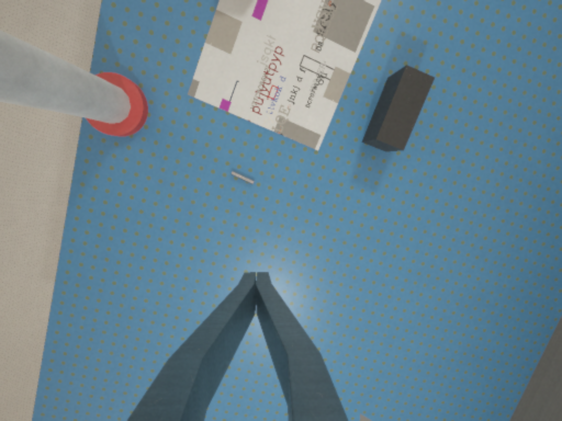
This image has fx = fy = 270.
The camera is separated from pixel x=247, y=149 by 44.7 cm.
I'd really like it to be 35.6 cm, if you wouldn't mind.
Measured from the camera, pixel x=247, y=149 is 44.7 cm away.
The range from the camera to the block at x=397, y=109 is 39.2 cm.
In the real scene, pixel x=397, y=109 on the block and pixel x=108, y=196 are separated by 47.5 cm, point to point.
